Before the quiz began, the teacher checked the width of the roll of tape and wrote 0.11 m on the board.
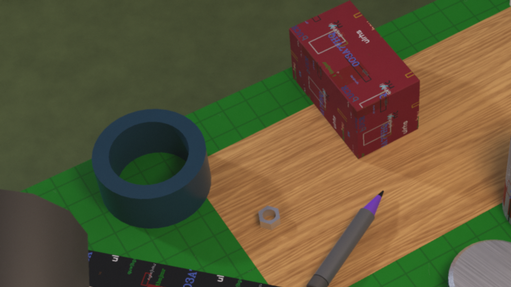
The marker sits 1.28 m from the camera.
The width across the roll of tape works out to 0.11 m.
